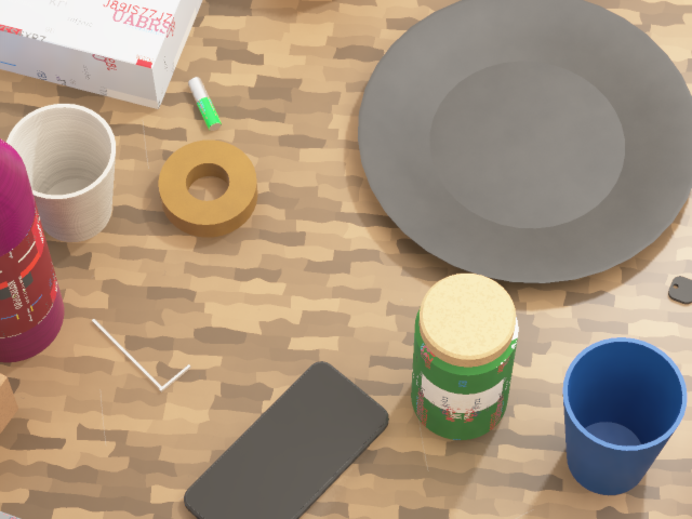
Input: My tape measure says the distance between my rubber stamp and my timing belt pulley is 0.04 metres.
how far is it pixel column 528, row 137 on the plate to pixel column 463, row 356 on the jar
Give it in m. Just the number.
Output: 0.28
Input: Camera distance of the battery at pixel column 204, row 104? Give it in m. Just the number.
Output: 1.54
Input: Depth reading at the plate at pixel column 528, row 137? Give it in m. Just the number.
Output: 1.54
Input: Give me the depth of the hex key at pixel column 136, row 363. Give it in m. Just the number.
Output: 1.45
